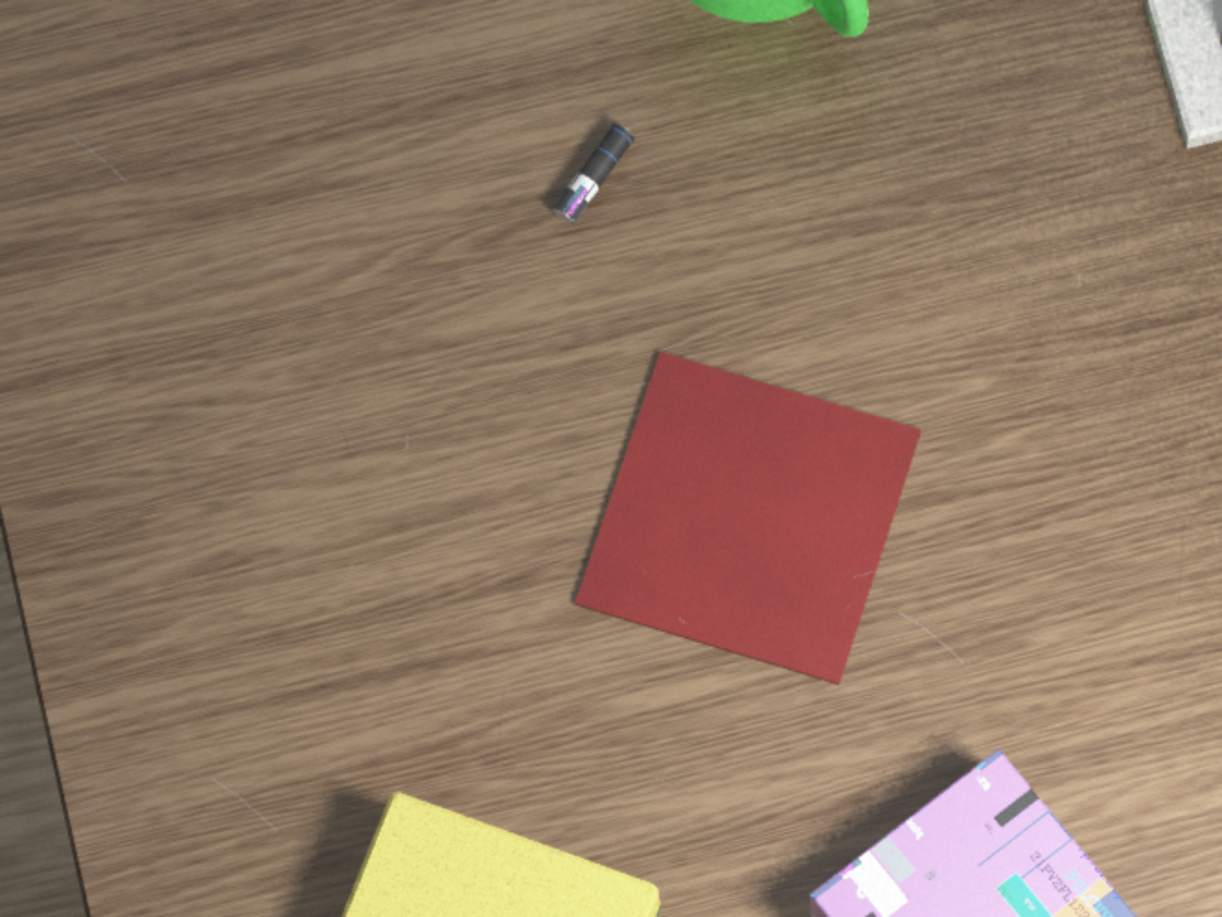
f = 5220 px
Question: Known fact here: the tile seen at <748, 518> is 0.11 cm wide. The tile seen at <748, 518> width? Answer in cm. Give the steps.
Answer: 0.11 cm can't be right, so I'll go by the picture.
Depth ≈ 207.8 cm
Opposite edges: (618, 476), (878, 558)
Span in pixels = √((878 − 618)² + (558 − 476)²) = 273 px
Real span = depth × span in pixels ÷ focal length = 207.8 × 273 ÷ 5220 = 10.9 cm
